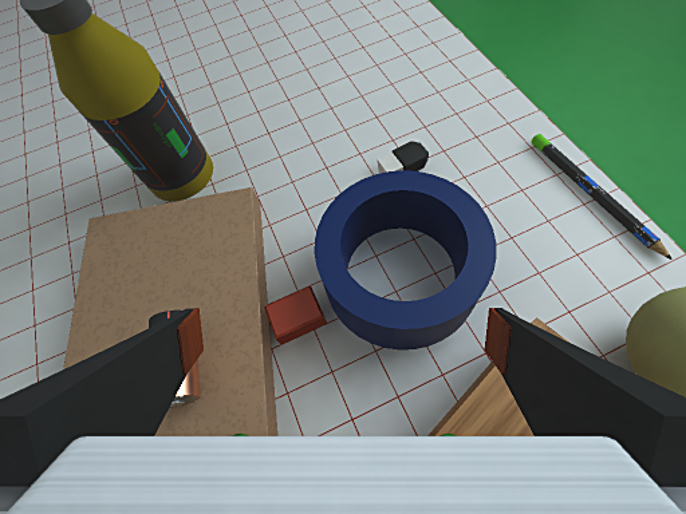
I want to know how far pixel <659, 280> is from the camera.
254 mm.
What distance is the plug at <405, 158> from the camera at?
303 mm.
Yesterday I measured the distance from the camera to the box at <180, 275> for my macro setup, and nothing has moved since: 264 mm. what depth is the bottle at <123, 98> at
236 mm.
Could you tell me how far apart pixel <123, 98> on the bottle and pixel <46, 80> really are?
275 mm.
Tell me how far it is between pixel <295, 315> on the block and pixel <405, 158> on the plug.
150 mm.
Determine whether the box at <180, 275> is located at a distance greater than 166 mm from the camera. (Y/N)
Y.
